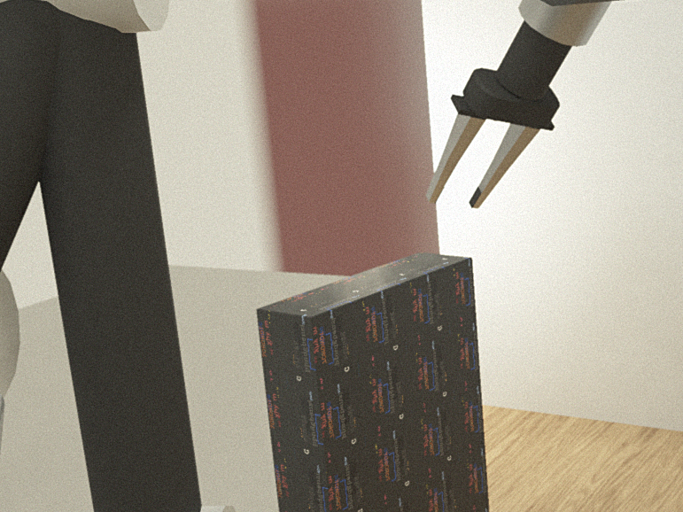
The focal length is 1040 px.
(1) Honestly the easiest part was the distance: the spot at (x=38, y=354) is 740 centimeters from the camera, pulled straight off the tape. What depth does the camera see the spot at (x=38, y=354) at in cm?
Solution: It's 740 centimeters.
